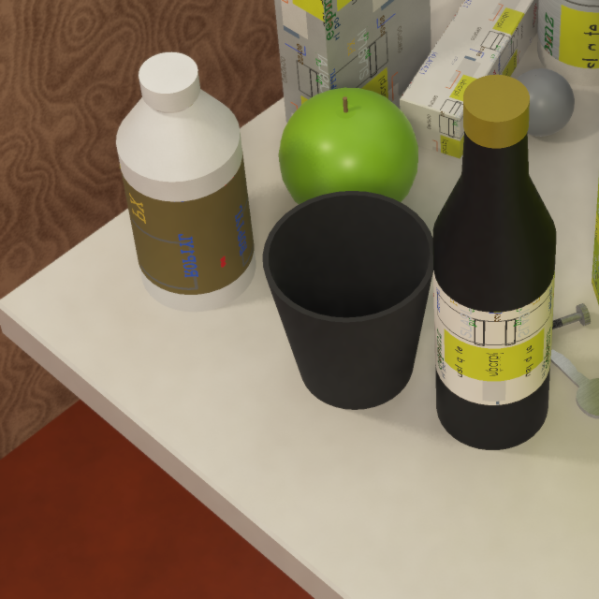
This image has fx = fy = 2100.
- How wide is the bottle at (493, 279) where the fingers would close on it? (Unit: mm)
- My estimate is 58 millimetres.
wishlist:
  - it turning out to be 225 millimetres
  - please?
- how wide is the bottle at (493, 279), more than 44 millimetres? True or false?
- True.
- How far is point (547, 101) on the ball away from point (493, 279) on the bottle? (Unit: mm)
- The distance is about 249 millimetres.
